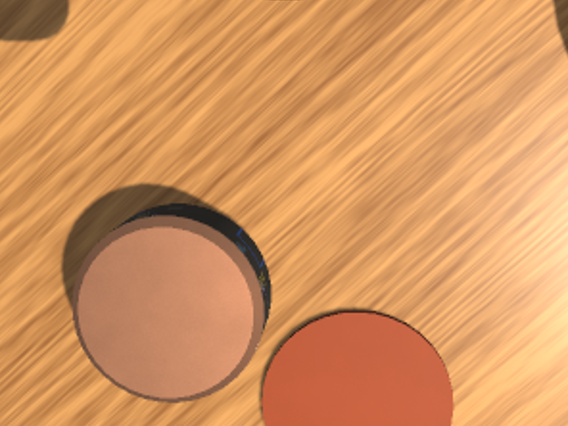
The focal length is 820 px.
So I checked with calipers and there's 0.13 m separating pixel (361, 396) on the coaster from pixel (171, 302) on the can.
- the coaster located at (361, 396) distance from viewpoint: 0.5 m.
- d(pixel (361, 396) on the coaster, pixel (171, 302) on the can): 0.13 m.
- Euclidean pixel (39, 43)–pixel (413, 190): 0.23 m.
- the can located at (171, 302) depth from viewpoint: 0.45 m.
